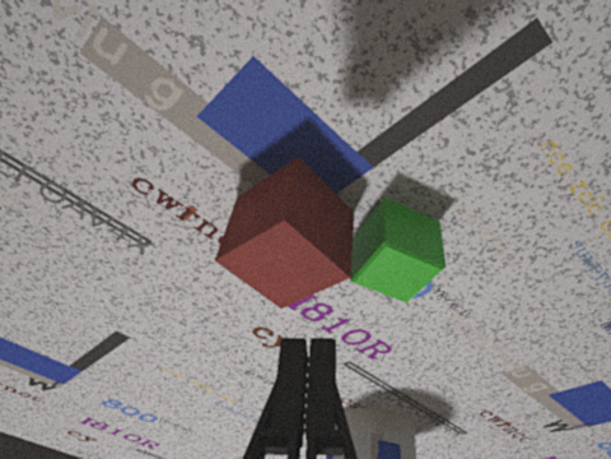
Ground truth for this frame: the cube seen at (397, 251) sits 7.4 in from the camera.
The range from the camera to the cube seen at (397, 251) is 7.4 in.
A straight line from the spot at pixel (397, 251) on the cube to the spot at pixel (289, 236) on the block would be 1.9 in long.
